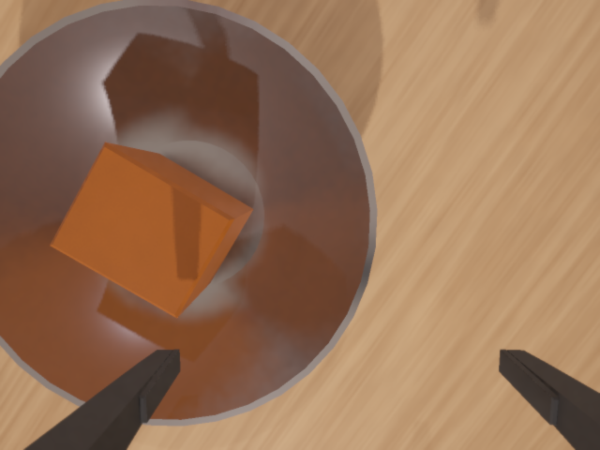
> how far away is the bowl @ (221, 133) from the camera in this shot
roughly 8 inches
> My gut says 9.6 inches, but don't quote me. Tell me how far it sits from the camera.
roughly 8 inches
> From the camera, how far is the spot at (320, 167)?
roughly 7.3 inches
